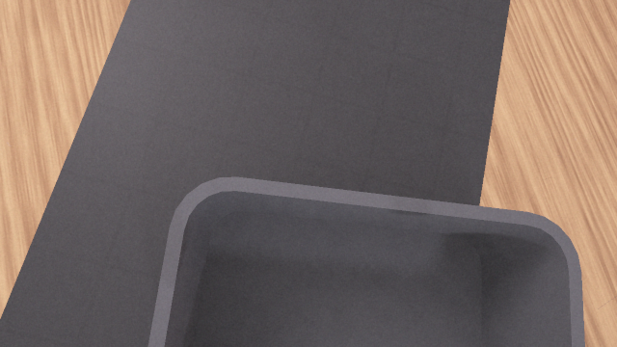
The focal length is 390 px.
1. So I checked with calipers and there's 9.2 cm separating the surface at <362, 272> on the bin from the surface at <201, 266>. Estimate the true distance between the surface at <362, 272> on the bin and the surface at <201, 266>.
9.2 cm
